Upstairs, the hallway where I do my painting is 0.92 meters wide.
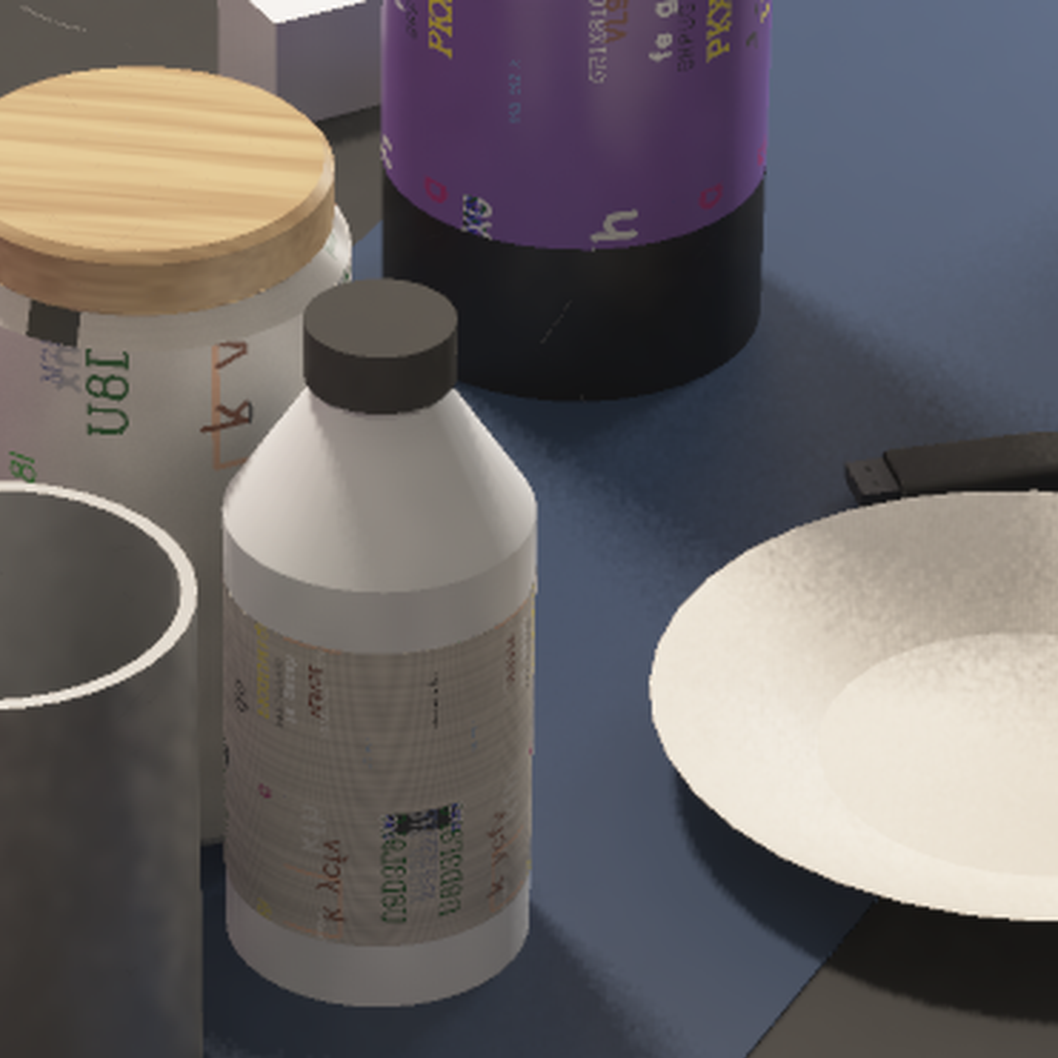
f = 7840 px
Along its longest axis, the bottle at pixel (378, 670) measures 0.15 meters.
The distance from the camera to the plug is 1.75 meters.
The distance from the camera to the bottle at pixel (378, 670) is 1.54 meters.
